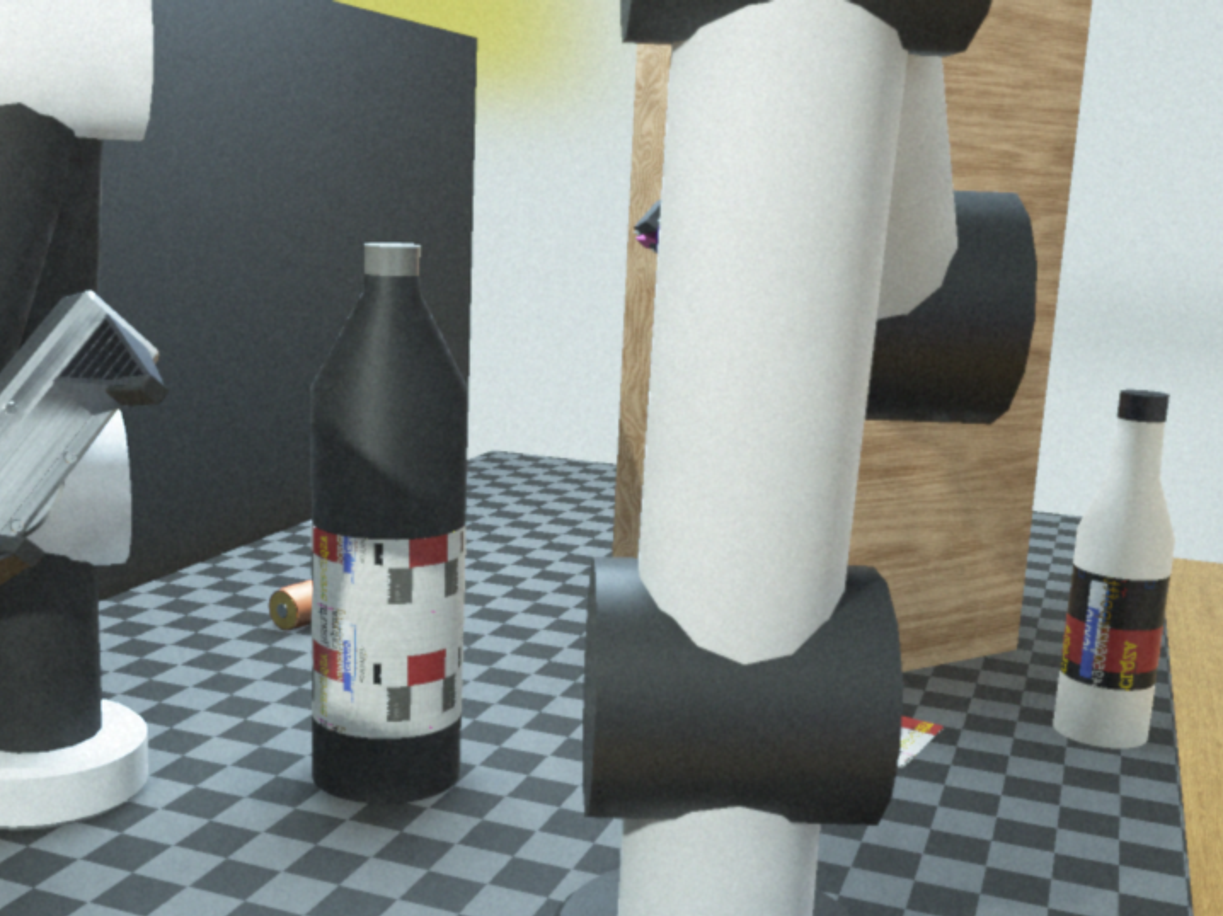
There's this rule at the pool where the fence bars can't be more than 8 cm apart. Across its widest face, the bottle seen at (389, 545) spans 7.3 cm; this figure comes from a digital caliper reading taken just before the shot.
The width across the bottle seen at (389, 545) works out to 7.3 cm.
